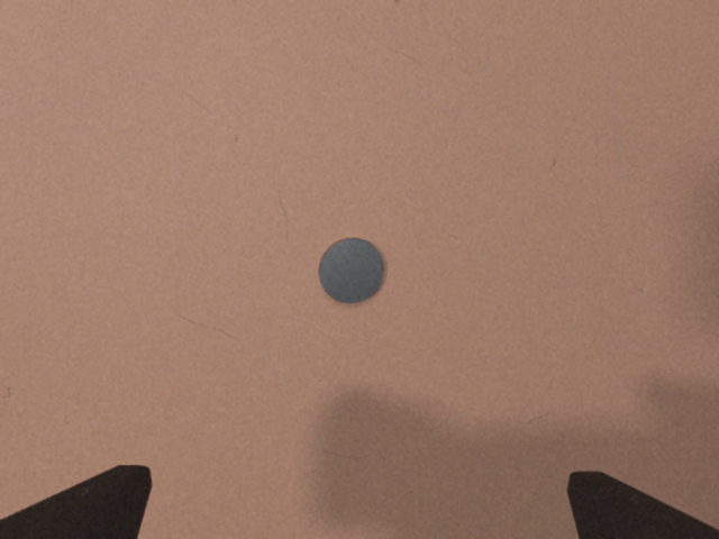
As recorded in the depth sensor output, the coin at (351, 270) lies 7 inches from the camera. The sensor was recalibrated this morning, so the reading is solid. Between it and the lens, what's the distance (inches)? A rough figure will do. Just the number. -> 7
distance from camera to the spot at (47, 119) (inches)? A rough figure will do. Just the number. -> 6
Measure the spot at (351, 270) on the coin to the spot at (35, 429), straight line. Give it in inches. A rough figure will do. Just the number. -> 3
